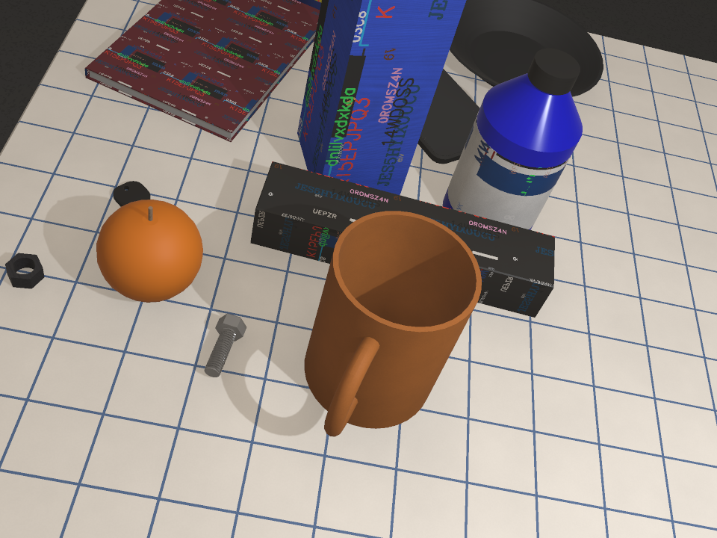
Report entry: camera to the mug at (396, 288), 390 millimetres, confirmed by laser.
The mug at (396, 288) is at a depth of 390 millimetres.
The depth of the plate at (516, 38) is 587 millimetres.
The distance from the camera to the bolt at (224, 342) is 377 millimetres.
